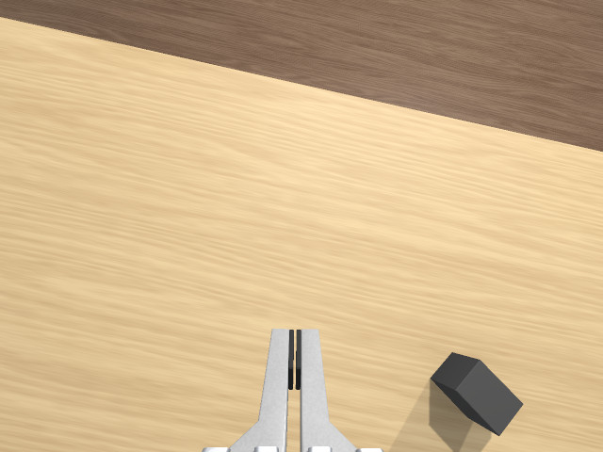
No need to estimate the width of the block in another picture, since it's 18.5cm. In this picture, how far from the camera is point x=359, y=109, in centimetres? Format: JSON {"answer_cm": 25}
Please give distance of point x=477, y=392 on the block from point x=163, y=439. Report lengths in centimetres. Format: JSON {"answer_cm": 18.1}
